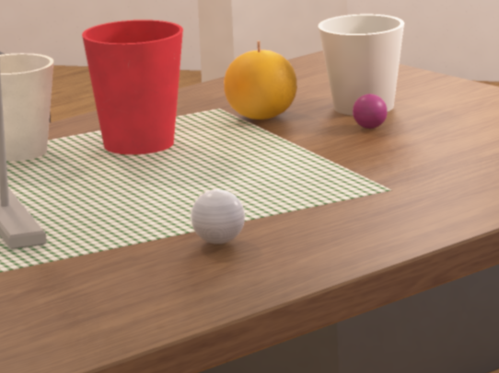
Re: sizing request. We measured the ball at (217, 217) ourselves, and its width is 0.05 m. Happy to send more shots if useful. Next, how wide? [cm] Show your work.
Actual span ≈ 5.0 cm (from the question)
So the width is 5.0 cm.
